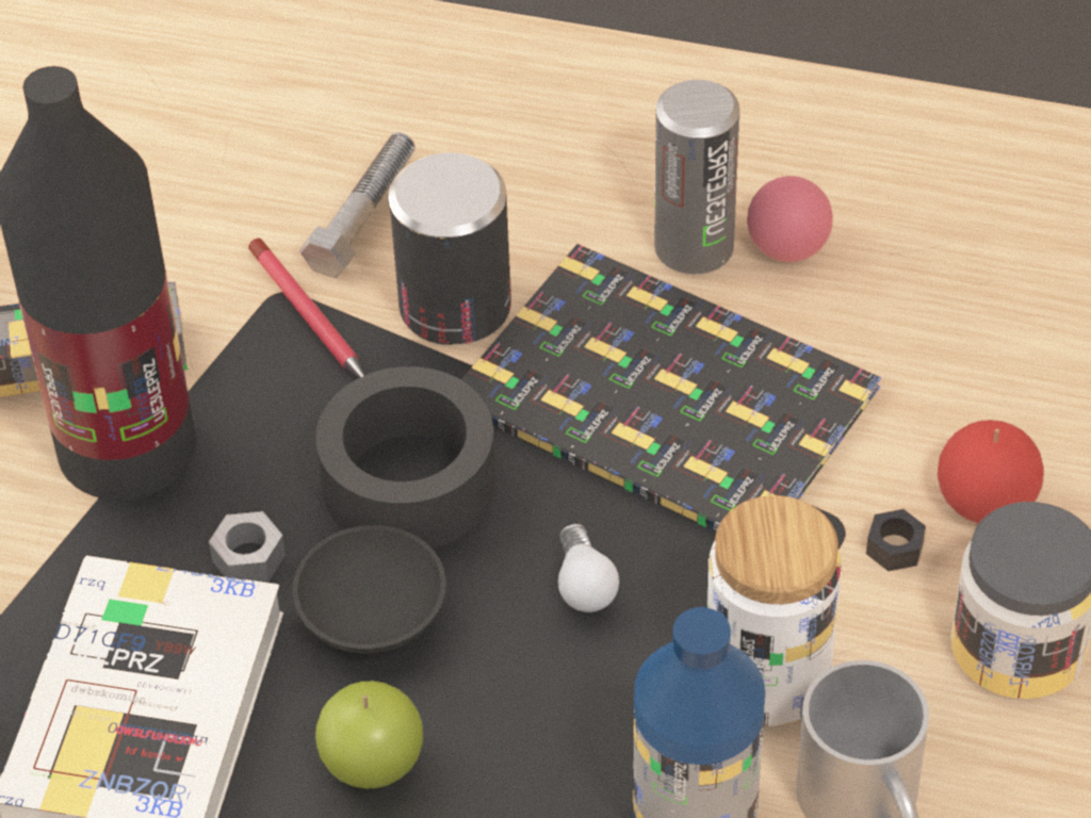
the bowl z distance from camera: 5.5 ft
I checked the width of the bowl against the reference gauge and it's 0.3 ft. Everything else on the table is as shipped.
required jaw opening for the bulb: 0.1 ft
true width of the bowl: 0.3 ft
